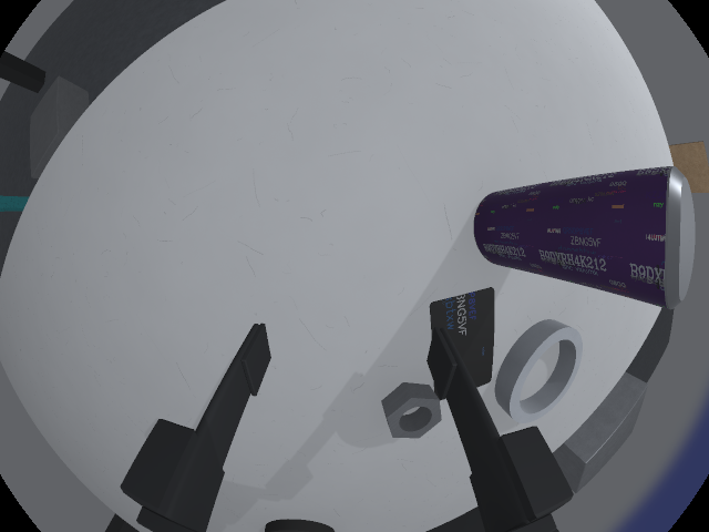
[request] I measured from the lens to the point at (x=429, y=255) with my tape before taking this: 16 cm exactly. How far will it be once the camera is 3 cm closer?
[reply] 13 cm
